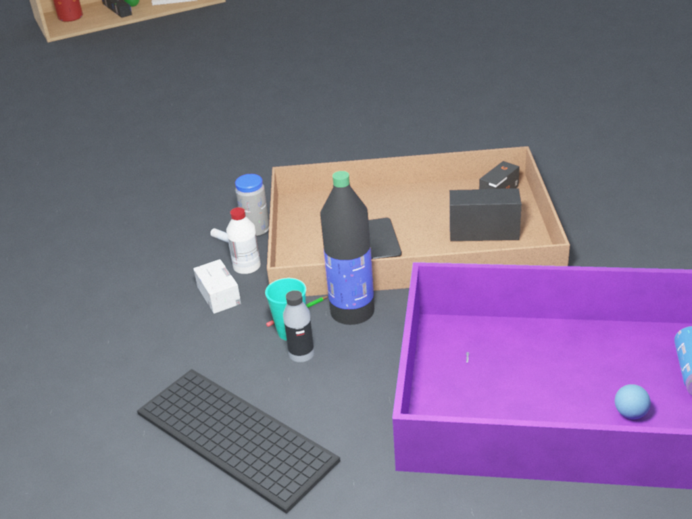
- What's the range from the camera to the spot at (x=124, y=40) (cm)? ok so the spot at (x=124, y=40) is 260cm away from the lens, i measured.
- 260 cm
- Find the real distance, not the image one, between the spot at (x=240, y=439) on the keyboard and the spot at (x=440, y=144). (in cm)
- approx. 93 cm
